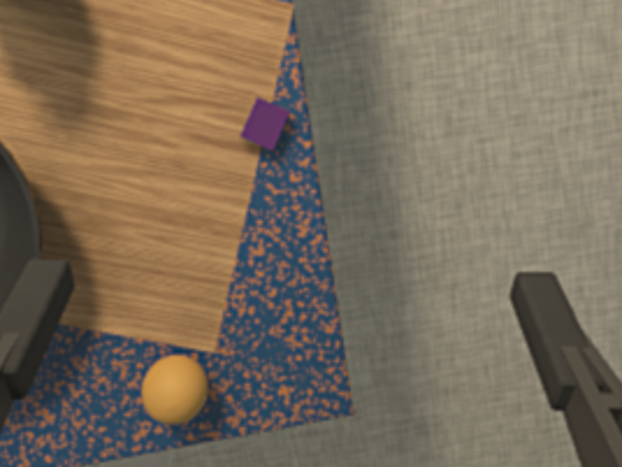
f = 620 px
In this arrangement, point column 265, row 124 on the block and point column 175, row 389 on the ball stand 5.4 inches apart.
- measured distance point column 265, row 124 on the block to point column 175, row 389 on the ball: 5.4 inches
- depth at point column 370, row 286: 34.6 inches
